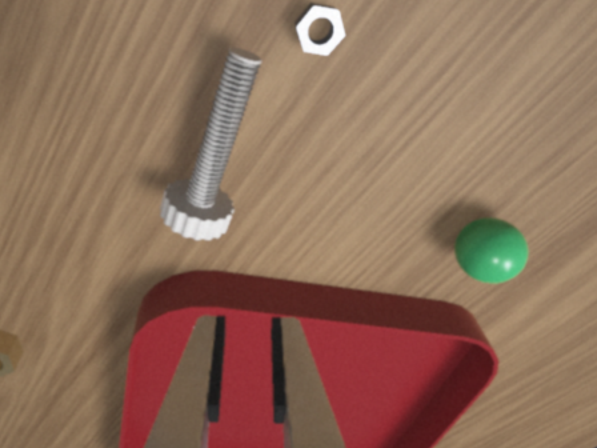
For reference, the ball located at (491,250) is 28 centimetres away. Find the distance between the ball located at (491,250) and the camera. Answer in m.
0.28
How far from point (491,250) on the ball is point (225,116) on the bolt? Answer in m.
0.18
